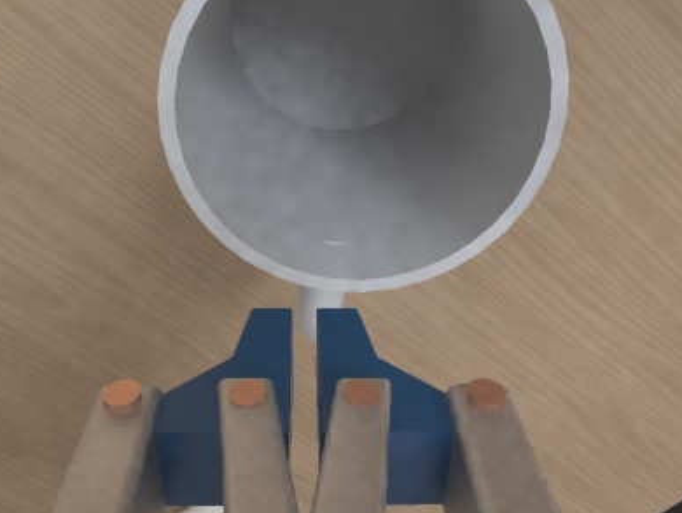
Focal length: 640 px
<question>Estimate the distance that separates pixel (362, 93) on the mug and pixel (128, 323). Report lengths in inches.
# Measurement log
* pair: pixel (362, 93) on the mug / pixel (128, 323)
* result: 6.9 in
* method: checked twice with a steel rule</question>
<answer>6.9</answer>
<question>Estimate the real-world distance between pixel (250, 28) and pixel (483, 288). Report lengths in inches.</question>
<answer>6.9</answer>
